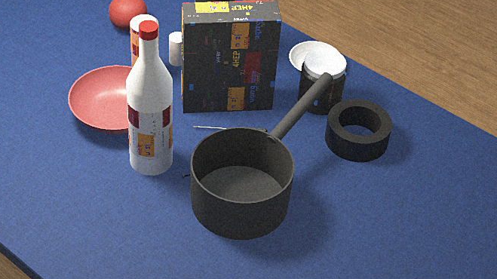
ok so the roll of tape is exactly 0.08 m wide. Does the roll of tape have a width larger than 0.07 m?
yep
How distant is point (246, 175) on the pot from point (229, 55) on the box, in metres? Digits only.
0.16
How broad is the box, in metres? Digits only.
0.12
